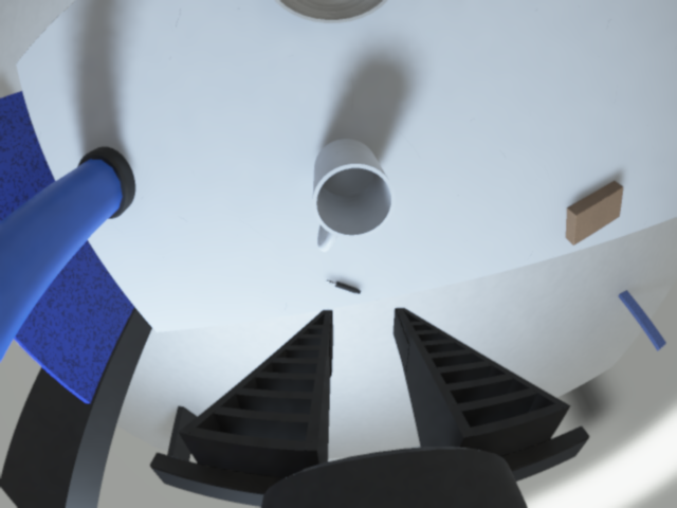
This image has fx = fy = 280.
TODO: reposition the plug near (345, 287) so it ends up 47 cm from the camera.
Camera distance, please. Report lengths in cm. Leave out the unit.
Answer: 36.9
